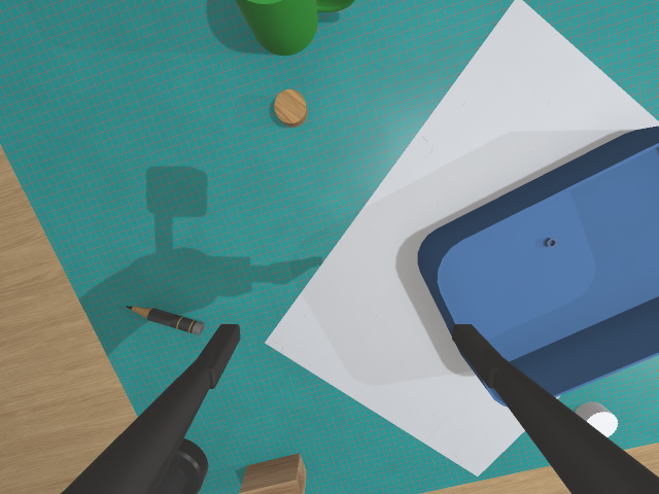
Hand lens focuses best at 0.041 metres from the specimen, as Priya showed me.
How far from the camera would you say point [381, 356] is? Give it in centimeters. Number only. 36.3
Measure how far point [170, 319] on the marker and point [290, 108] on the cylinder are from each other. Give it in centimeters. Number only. 26.9
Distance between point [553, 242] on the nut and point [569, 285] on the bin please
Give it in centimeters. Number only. 5.8
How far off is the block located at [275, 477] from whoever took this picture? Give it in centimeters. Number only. 37.3
